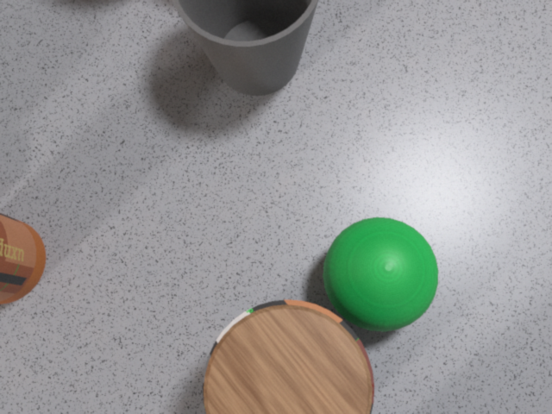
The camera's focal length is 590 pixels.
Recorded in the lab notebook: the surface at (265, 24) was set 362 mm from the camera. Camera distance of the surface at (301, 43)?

305 mm

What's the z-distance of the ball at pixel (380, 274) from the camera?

273 mm

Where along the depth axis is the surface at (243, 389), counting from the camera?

234 mm

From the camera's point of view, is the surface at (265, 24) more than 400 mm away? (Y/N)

N

